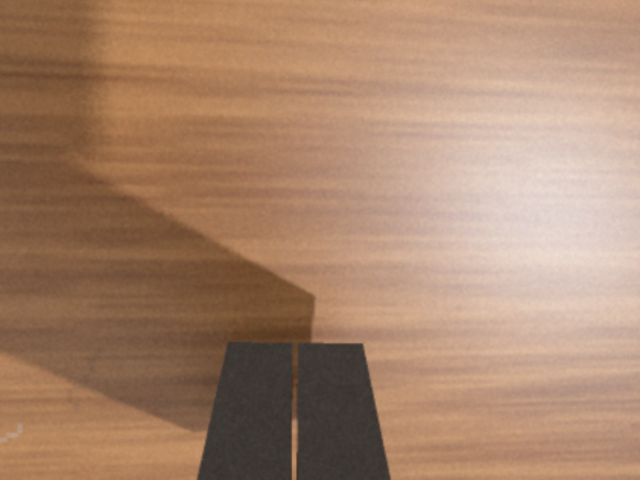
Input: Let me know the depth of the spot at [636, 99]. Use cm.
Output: About 10.8 centimeters.
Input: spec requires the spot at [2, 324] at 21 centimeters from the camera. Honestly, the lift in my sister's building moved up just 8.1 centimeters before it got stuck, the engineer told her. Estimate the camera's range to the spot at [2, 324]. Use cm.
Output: About 10.3 centimeters.
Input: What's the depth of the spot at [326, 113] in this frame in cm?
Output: About 10.1 centimeters.
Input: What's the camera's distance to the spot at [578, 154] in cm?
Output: About 11 centimeters.
